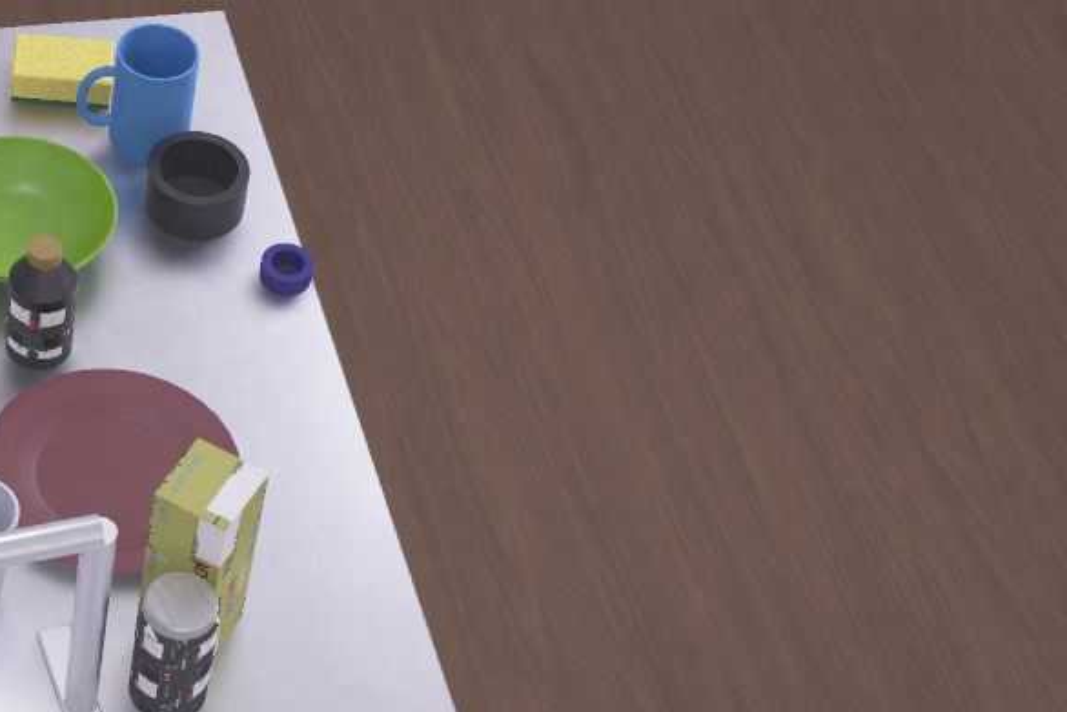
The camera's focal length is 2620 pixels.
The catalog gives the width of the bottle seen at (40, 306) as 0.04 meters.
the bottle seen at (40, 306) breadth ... 0.04 meters
